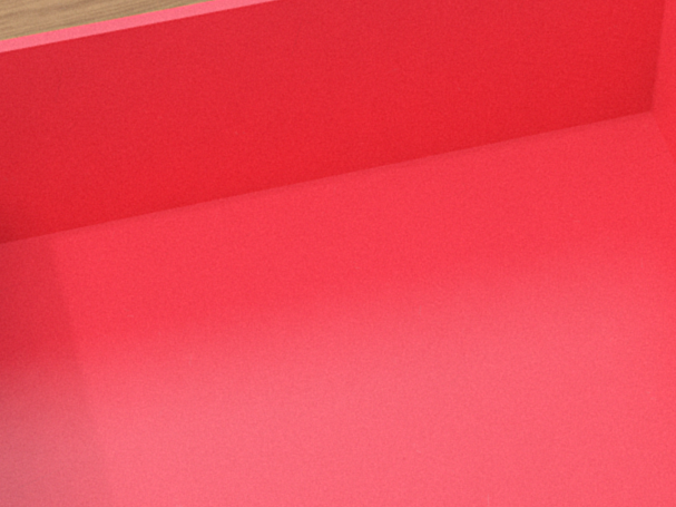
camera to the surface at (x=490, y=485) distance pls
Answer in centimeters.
64.3 centimeters
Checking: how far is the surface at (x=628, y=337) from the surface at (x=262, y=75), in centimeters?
12.9 centimeters
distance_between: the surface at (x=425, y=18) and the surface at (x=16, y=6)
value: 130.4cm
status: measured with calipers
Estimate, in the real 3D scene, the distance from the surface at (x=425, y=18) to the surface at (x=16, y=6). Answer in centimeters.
130.4 centimeters
